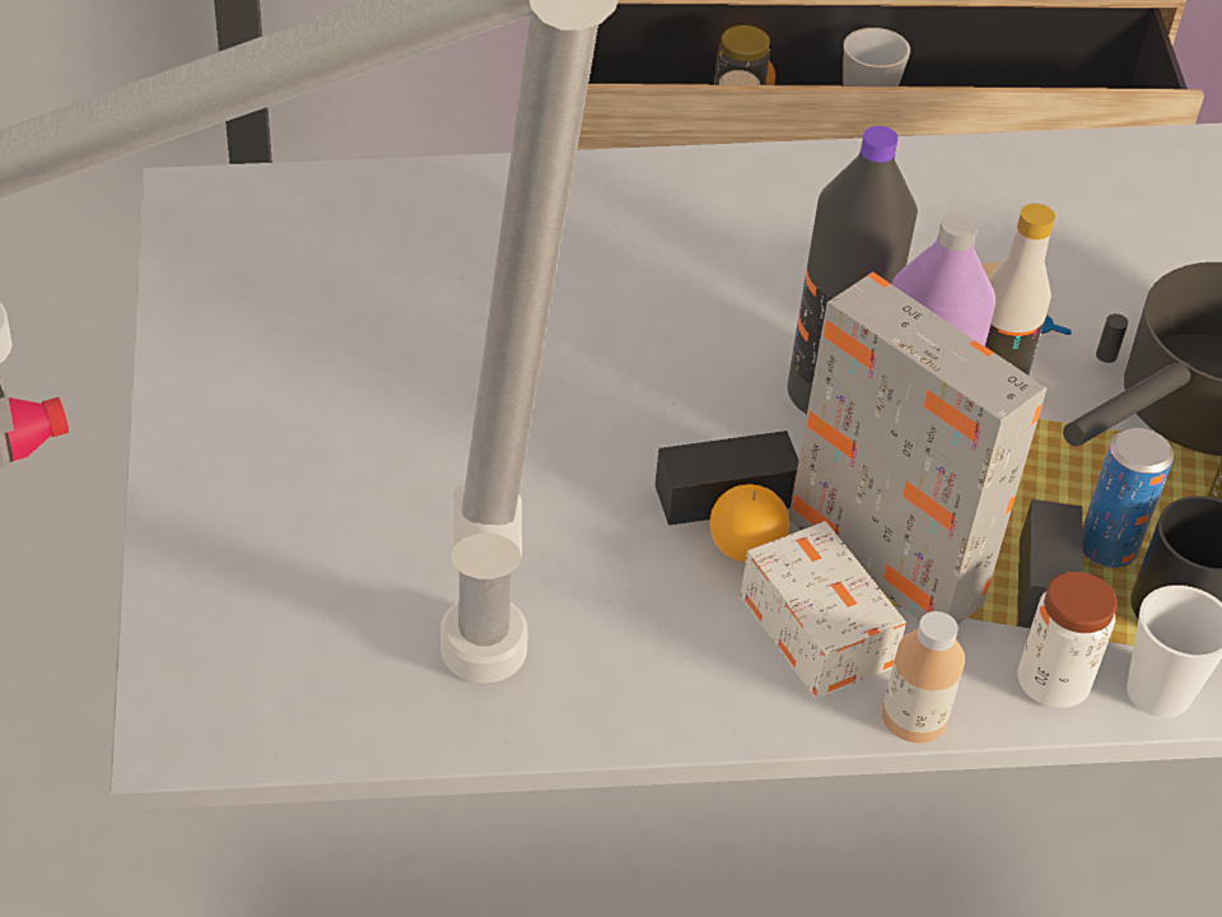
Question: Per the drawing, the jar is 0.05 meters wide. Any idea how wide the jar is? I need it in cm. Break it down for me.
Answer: Physical size = 5.0 cm, as given
No estimate is needed, so the answer is 5.0 cm.
